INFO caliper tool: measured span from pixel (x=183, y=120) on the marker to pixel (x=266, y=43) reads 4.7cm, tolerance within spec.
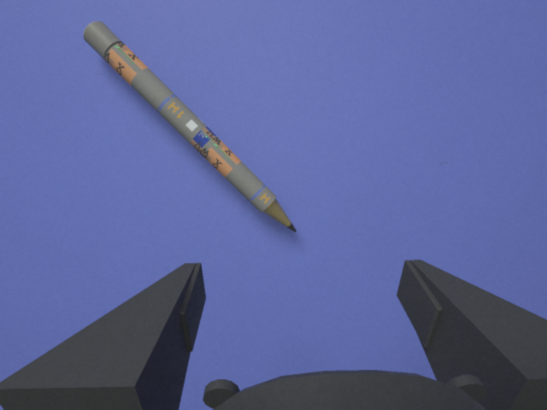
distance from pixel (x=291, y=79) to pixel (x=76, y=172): 10.6cm
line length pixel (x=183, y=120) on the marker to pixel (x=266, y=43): 4.7cm
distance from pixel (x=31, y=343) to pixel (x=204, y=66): 16.9cm
